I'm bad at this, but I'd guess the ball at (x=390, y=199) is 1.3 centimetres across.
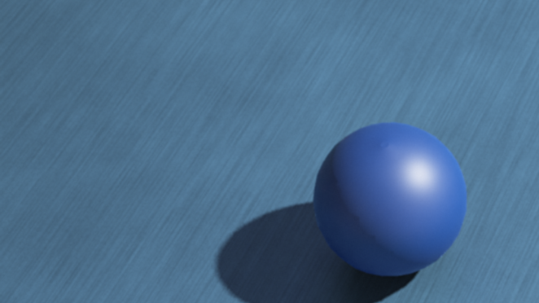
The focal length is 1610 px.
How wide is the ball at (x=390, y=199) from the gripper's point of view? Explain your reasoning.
Distance from the camera ≈ 41.0 cm
Endpoints: (313, 199), (466, 199)
Size in pixels = 466 − 313 = 153 px
True size = distance from the camera × size in pixels ÷ focal length = 41.0 × 153 ÷ 1610 = 3.9 cm
